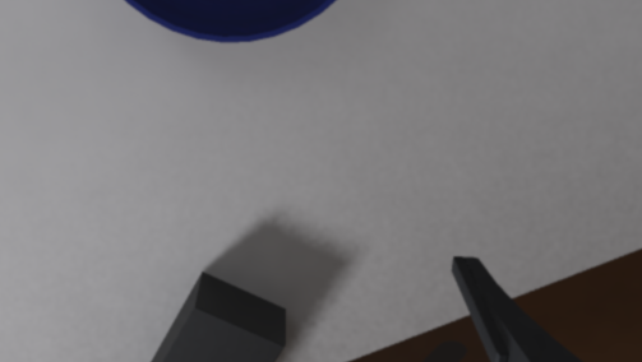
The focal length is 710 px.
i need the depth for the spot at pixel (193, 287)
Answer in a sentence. The range from the camera to the spot at pixel (193, 287) is 44.3 centimetres.
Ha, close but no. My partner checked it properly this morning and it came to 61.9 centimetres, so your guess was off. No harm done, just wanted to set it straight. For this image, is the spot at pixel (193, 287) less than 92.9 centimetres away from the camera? Yep
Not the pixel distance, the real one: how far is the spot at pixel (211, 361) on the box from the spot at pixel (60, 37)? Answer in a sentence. From the spot at pixel (211, 361) on the box to the spot at pixel (60, 37) it is 28.7 centimetres.
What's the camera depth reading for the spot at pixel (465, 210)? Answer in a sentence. The range from the camera to the spot at pixel (465, 210) is 59.8 centimetres.
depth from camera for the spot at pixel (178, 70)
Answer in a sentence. The camera is separated from the spot at pixel (178, 70) by 53.6 centimetres.
